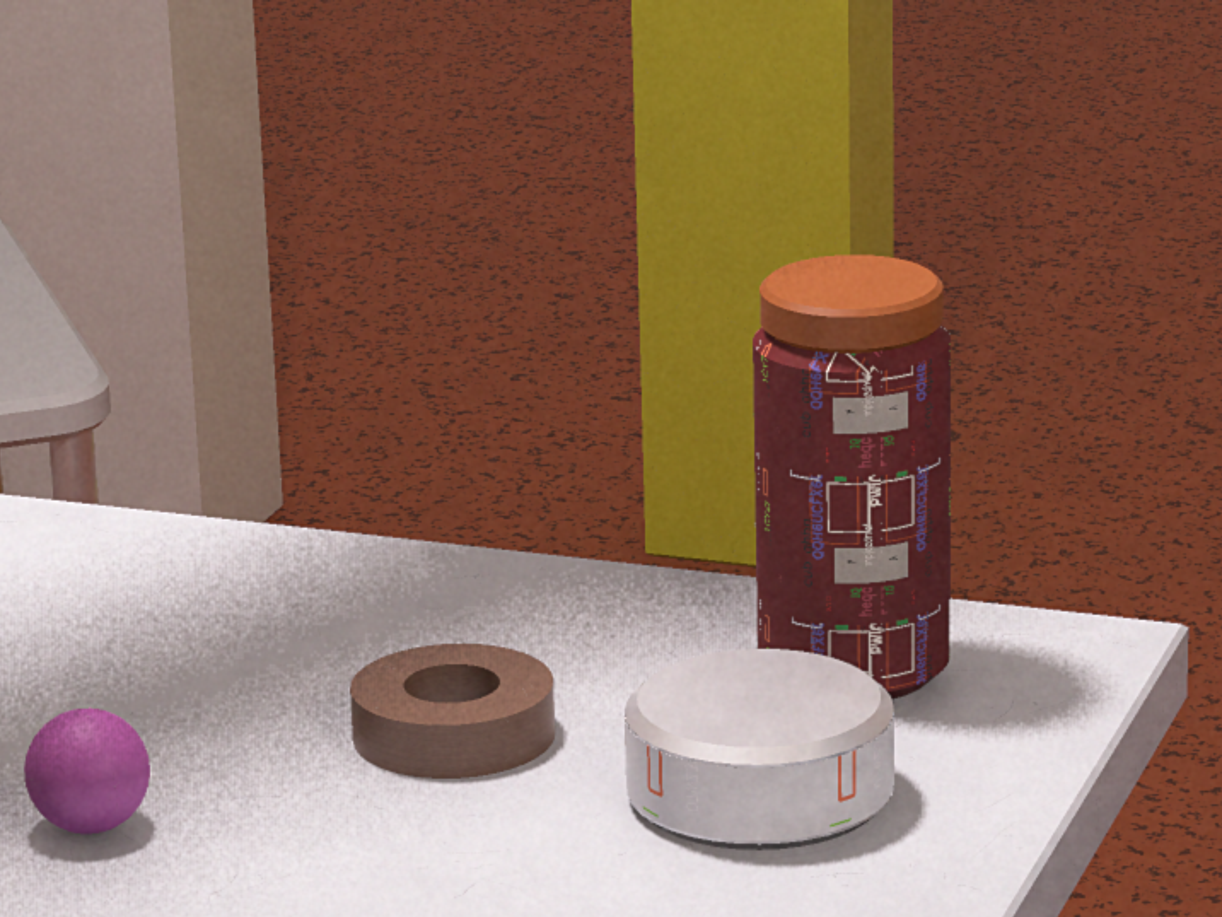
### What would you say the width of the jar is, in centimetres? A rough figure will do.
about 6 cm

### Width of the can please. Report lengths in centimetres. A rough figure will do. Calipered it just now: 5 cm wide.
5 cm

